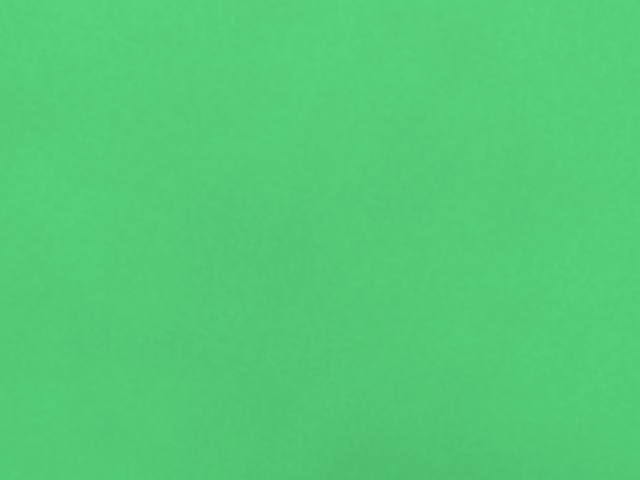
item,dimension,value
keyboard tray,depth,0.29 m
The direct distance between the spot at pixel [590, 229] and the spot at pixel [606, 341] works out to 0.014 m.
